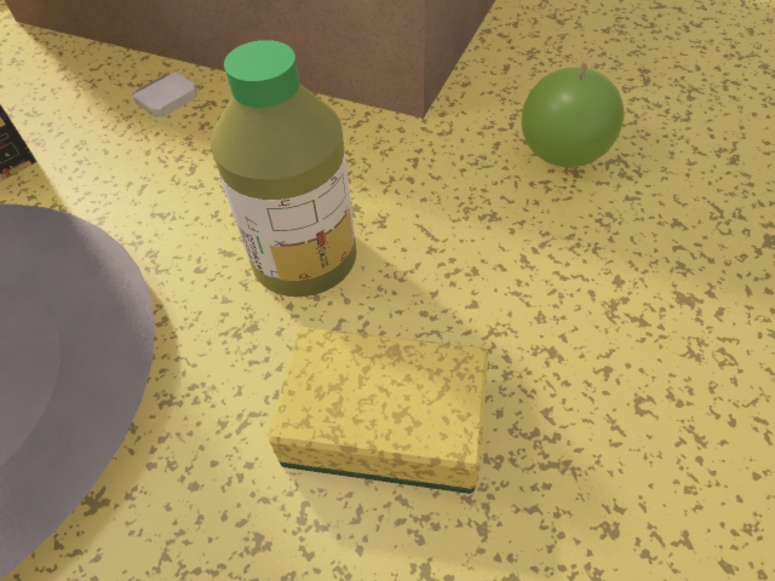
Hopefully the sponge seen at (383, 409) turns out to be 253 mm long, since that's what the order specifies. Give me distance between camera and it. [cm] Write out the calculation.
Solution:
Real size ≈ 9.0 cm
Edges: (280, 392), (484, 421)
Apparent size = √((484 - 280)² + (421 - 392)²) = 206 px
Focal length ≈ 610 px
Distance from the camera = focal length · real size / apparent size = 610 · 9.0 / 206 = 26.7 cm
